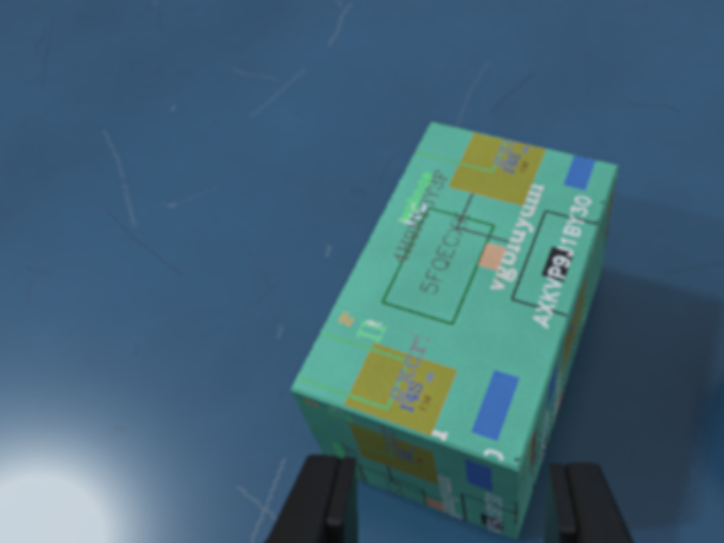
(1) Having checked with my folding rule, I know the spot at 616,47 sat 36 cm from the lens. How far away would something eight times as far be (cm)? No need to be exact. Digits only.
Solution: 288
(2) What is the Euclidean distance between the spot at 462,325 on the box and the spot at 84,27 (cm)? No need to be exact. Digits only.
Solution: 30
